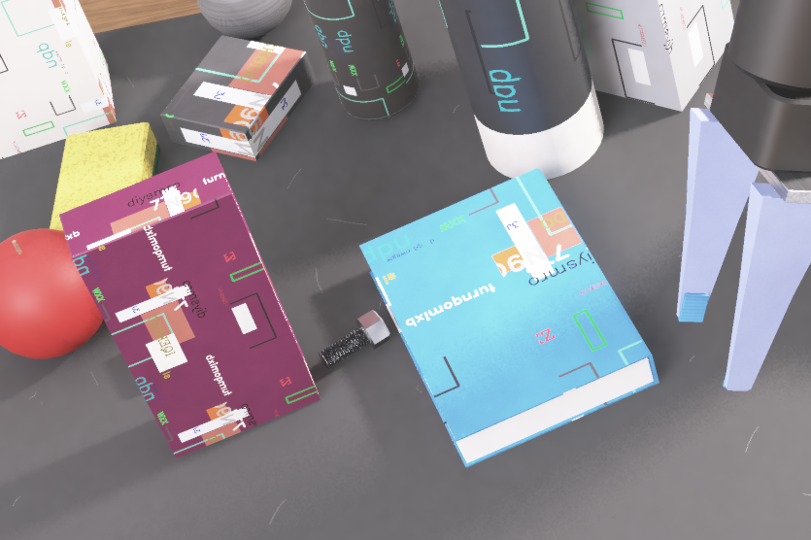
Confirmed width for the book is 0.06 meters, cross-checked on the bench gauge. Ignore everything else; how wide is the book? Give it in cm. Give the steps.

Physical span = 6.0 cm (given)
No estimate is needed, so the answer is 6.0 cm.
